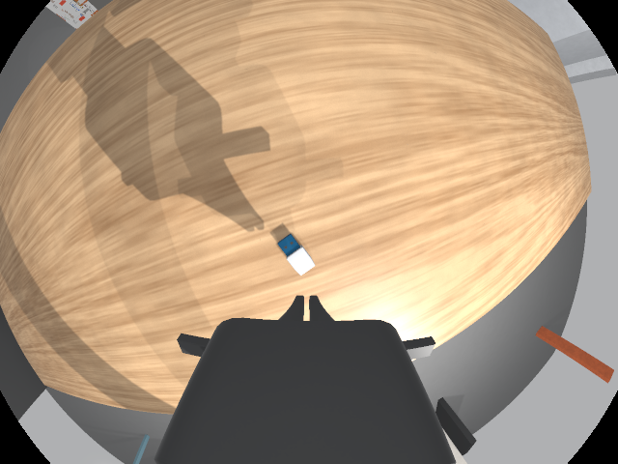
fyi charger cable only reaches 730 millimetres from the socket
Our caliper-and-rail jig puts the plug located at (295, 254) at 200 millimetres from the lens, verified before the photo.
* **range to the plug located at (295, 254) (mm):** 200
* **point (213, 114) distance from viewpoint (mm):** 179
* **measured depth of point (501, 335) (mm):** 1506
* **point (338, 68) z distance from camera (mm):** 185
